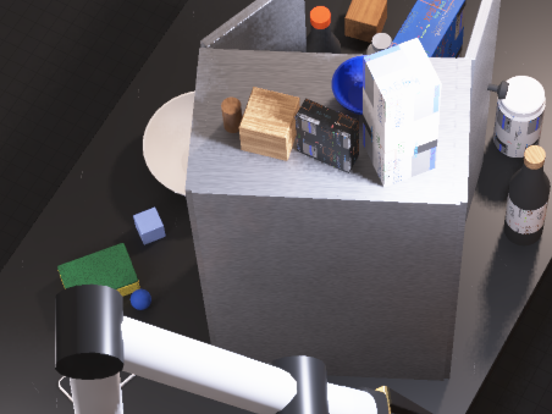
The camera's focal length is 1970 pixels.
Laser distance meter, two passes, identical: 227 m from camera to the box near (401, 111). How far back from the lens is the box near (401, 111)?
227 m can't be right. It looks like about 227 centimetres.
